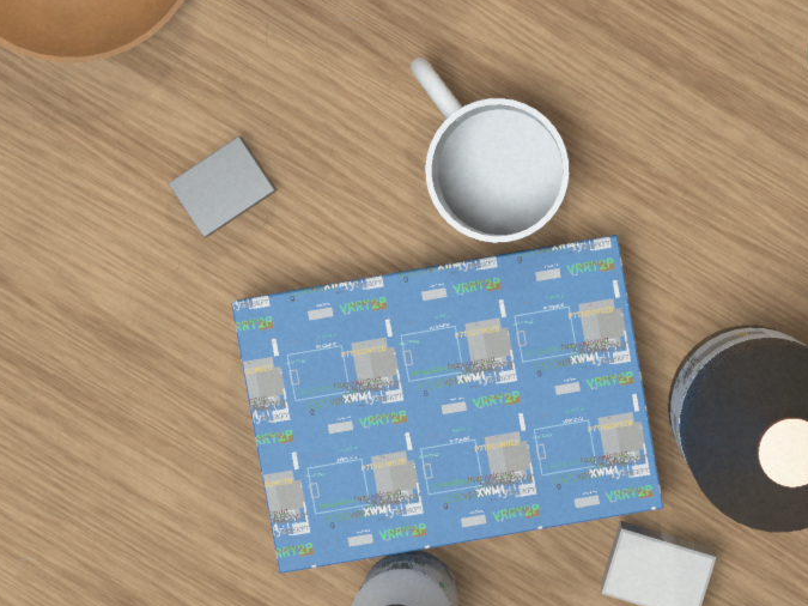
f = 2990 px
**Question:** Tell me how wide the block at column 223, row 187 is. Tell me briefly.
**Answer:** The block at column 223, row 187: about 0.05 metres.

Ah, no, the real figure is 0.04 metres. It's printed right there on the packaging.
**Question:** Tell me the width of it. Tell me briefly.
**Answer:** 0.04 metres wide.

